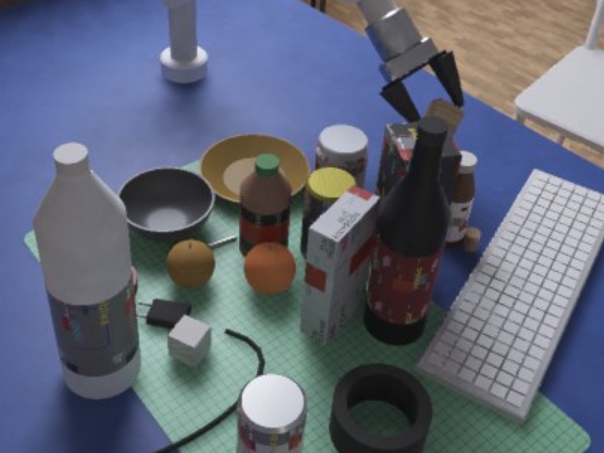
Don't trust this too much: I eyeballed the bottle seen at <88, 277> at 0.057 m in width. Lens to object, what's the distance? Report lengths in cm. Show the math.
True size ~ 8.2 cm
Opposite edges: (44, 275), (130, 266)
Apparent size = sqrt((130 - 44)**2 + (275 - 266)**2) = 86 px
Focal length ~ 810 px
Depth = focal length * true size / apparent size = 810 * 8.2 / 86 = 77.2 cm
